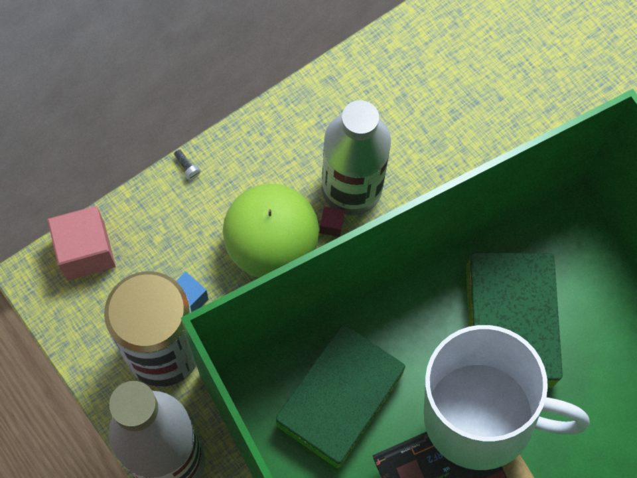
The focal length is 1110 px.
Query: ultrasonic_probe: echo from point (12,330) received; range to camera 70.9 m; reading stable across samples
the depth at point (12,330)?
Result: Roughly 70.9 in. The 70.9 m figure must have the wrong number or unit.
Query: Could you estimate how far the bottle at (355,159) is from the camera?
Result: approx. 36.3 in
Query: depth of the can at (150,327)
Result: approx. 33.6 in
